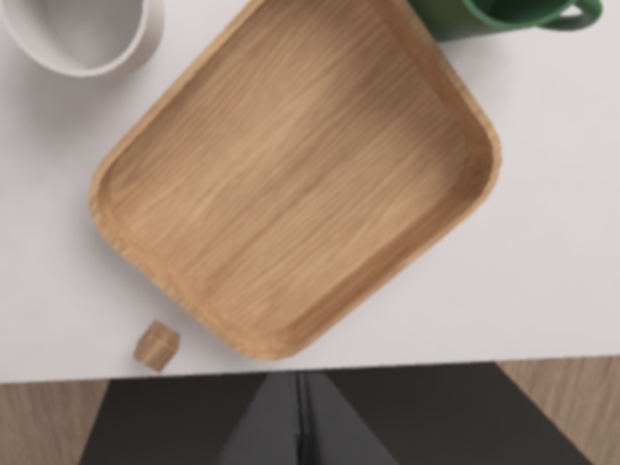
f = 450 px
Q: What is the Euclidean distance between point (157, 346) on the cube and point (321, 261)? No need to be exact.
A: Straight line: 6 inches.
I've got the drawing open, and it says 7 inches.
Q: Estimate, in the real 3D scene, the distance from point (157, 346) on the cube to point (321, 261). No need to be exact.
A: I get 7 inches.
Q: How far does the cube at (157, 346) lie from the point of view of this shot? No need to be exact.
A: The depth is 16 inches.
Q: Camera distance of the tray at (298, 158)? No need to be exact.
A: That's 16 inches.
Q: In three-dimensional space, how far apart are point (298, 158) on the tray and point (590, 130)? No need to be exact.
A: It comes to 10 inches.
